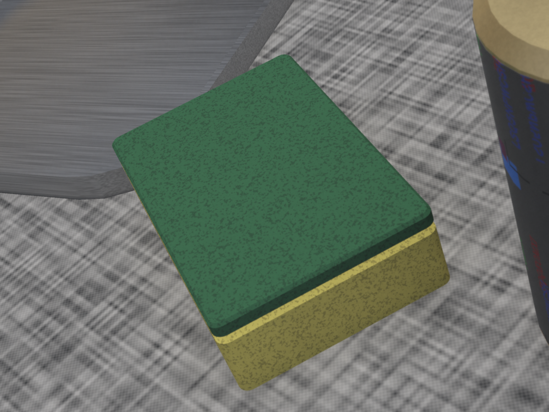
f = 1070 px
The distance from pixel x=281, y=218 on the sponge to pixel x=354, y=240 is 0.03 m.
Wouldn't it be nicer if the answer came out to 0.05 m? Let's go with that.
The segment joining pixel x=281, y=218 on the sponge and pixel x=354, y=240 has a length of 0.03 m.
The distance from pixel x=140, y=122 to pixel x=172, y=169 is 0.09 m.
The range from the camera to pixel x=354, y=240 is 0.31 m.
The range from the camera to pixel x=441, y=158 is 0.38 m.
